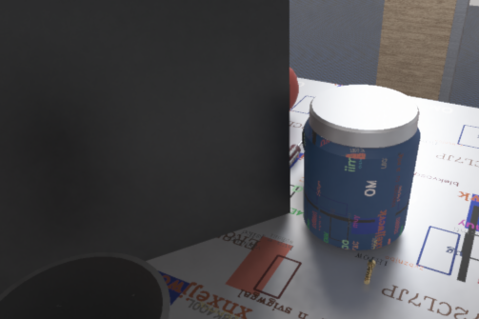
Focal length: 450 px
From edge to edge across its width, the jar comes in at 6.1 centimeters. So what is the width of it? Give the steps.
True span = 6.1 cm (from the question)
No estimate is needed, so the answer is 6.1 cm.
